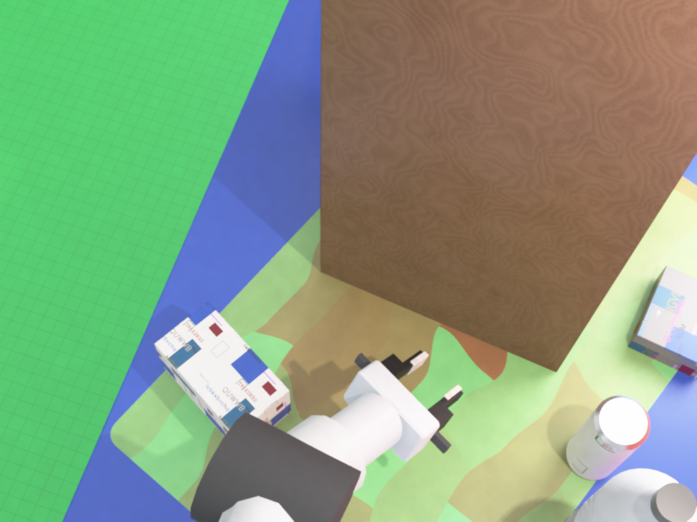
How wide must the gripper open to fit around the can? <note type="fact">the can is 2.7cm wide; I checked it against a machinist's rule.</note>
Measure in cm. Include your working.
Actual size = 2.7 cm (from the question)
No estimate is needed, so the answer is 2.7 cm.
